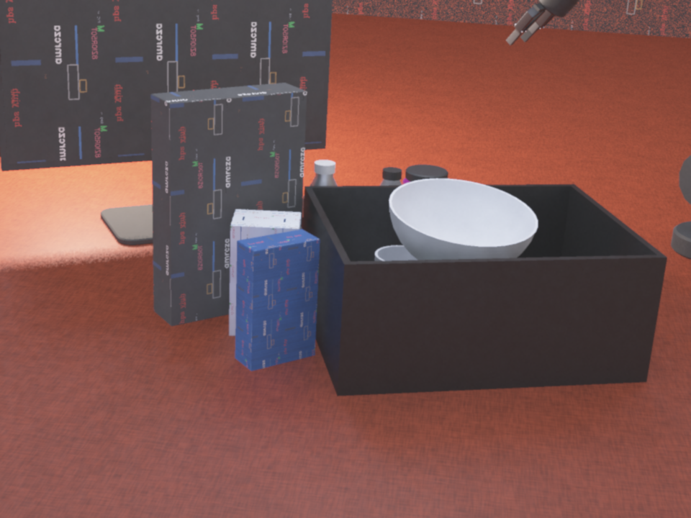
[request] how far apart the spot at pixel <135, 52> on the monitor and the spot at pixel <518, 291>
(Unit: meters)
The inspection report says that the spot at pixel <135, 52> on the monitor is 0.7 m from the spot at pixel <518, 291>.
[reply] 0.7 m
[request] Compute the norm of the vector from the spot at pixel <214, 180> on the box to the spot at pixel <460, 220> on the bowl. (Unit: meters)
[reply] approx. 0.31 m
